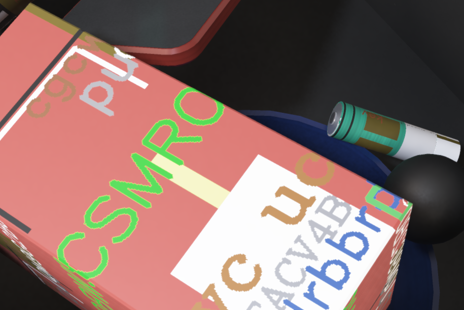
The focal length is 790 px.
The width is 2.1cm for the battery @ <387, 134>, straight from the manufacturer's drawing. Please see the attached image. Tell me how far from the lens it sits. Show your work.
True span = 2.1 cm (from the question)
Edges: (388, 155), (399, 121)
Span in pixels = sqrt((399 - 388)^2 + (155 - 121)^2) = 36 px
Distance = focal length * true span / span in pixels = 790 * 2.1 / 36 = 46.1 cm
